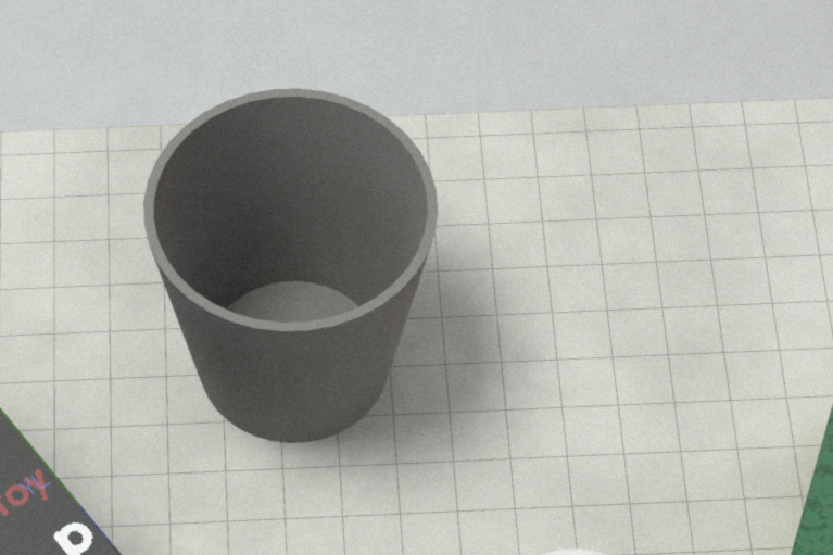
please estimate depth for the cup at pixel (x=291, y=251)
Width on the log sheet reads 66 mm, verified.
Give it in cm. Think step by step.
Actual size ≈ 6.6 cm (given)
Edge pixels: (174, 308), (437, 208)
Apparent size = sqrt((437 - 174)^2 + (308 - 208)^2) = 281 px
Focal length ≈ 3080 px
Distance = focal length * actual size / apparent size = 3080 * 6.6 / 281 = 72.3 cm
